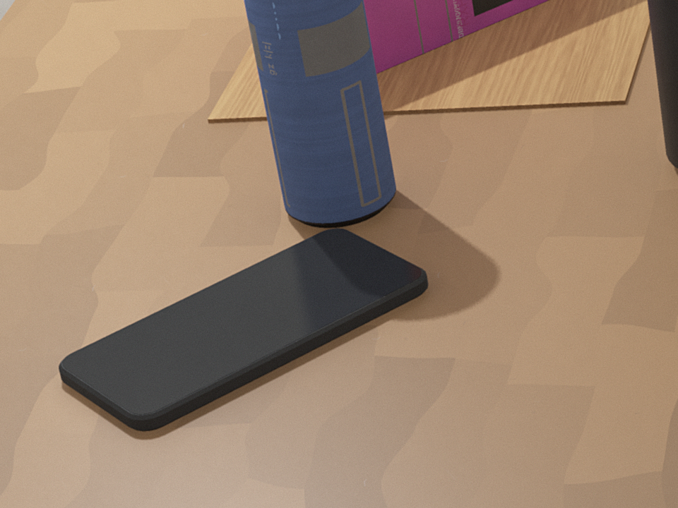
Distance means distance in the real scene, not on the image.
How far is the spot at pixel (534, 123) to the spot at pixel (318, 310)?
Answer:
~7.8 in
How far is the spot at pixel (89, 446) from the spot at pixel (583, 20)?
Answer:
Approximately 16.4 in.
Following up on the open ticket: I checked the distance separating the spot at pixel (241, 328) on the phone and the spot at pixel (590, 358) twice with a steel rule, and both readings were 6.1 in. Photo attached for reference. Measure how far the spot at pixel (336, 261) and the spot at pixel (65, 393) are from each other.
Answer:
It comes to 5.4 in.
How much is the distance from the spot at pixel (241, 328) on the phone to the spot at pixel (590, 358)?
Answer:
From what you told me, 6.1 in.
